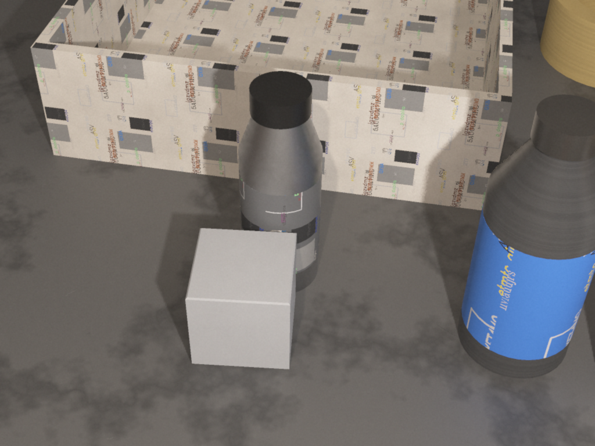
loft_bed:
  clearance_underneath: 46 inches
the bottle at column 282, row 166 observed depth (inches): 16.9
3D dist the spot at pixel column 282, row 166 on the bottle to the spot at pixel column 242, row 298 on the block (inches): 2.6
